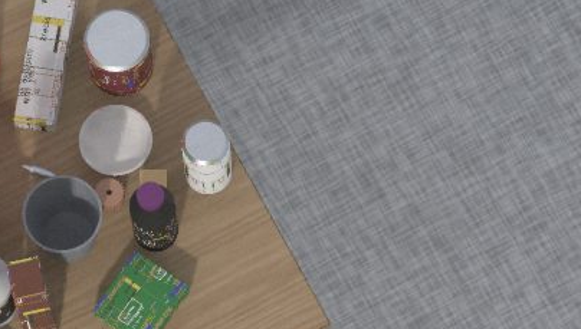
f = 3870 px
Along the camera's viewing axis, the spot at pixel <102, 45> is 4.31 m out.
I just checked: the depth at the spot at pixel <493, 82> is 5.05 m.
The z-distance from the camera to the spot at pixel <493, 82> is 5.05 m.
